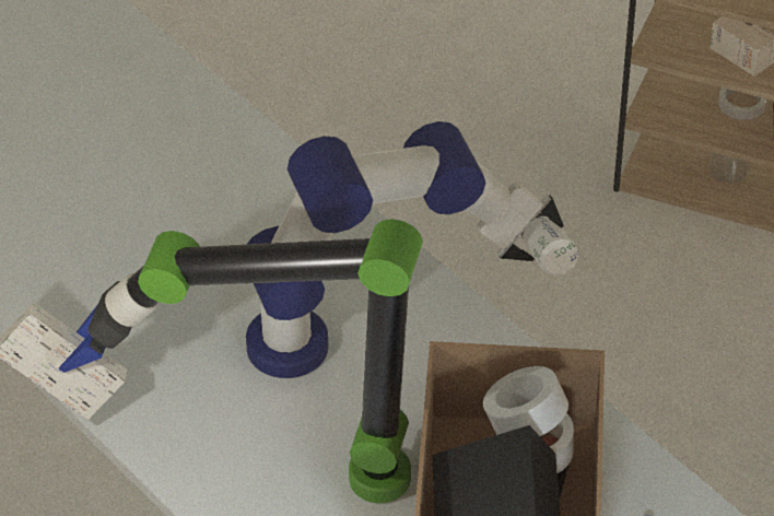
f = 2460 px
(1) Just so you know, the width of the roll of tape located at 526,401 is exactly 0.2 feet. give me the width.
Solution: It's 0.2 feet, as stated.
